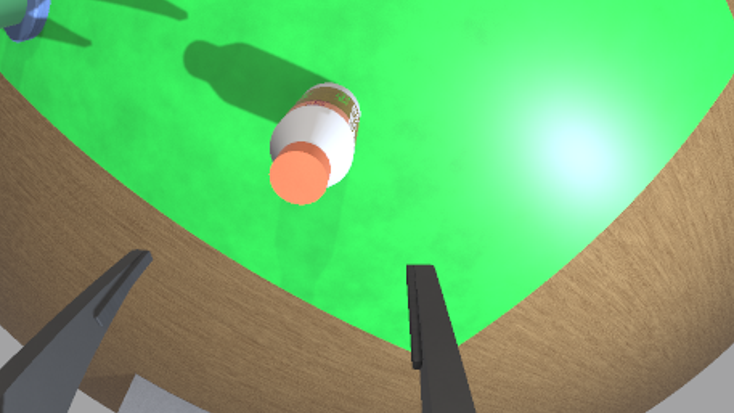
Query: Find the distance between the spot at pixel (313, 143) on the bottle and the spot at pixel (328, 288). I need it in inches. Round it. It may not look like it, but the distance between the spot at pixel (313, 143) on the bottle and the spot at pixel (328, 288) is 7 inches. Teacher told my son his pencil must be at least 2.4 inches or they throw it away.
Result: Measured point to point, the spot at pixel (313, 143) on the bottle and the spot at pixel (328, 288) are 7 inches apart.
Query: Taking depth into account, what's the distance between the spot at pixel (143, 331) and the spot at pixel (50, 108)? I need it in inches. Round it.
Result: A string stretched from the spot at pixel (143, 331) to the spot at pixel (50, 108) would measure 57 inches.
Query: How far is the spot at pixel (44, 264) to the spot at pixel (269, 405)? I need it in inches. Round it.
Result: The Euclidean distance from the spot at pixel (44, 264) to the spot at pixel (269, 405) measures 52 inches.
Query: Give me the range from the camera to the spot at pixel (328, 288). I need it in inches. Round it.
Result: In camera coordinates, the spot at pixel (328, 288) has a depth of 11 inches.
